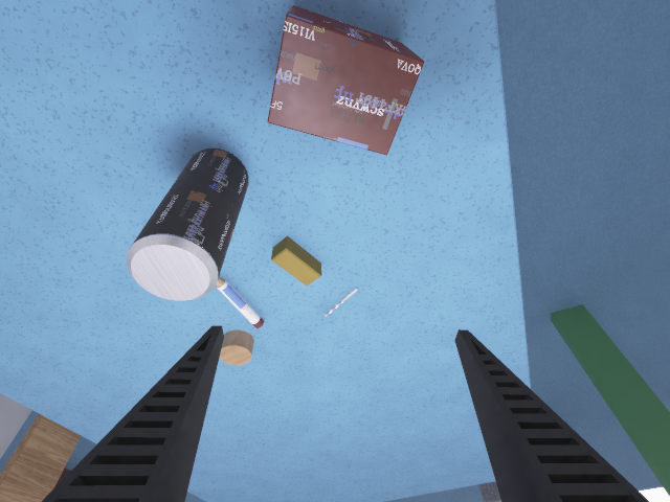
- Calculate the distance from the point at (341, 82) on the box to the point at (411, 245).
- around 8.2 inches
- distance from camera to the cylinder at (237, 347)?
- around 17 inches
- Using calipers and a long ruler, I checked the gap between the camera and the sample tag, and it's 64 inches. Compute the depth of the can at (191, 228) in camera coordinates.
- around 8.3 inches
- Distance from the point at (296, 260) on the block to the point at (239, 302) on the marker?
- around 3.9 inches
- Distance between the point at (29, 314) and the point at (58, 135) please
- around 9.8 inches
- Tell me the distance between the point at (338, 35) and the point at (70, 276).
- around 14.8 inches
